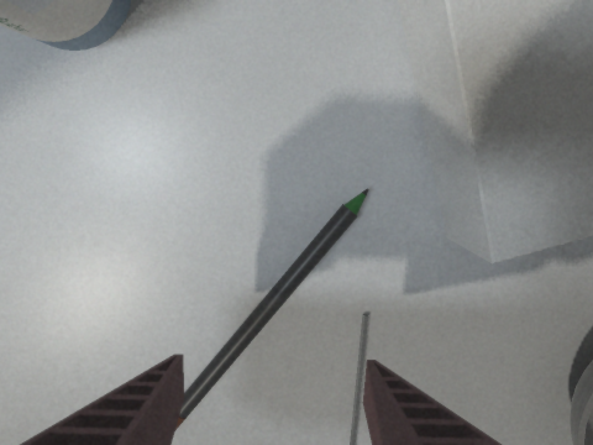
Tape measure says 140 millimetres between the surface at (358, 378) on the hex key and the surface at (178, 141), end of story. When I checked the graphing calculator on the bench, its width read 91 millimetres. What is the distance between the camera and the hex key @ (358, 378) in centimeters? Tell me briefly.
Depth: 19 cm.
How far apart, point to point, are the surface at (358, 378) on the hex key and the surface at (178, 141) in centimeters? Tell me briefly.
Based on your figure, 14 cm.
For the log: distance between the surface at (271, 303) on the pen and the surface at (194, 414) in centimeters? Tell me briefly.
7.5 cm
